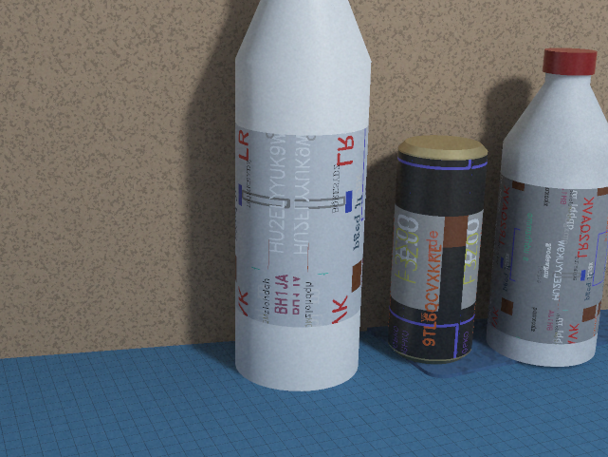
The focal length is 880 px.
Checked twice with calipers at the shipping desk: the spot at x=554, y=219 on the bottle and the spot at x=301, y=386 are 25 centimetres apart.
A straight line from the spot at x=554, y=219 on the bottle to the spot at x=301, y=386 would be 25 centimetres long.
